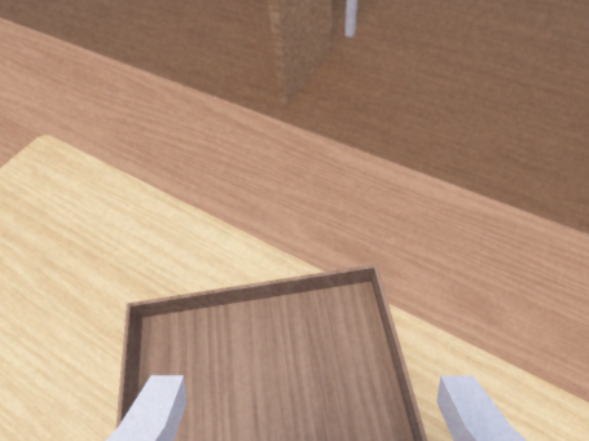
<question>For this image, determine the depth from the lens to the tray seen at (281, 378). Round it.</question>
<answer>11 inches</answer>
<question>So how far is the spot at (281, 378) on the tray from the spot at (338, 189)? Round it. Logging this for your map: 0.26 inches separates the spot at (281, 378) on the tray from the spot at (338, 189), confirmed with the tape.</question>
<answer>0.26 inches can't be right. It looks like about 7 inches.</answer>
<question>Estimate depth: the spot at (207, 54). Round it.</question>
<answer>71 inches</answer>
